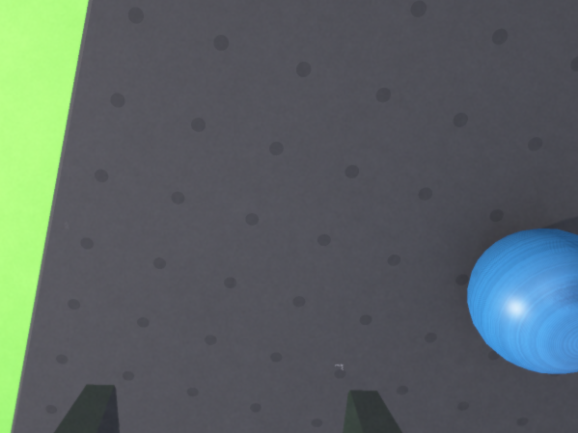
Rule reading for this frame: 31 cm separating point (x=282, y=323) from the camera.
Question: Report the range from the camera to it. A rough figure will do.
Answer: 31 cm.

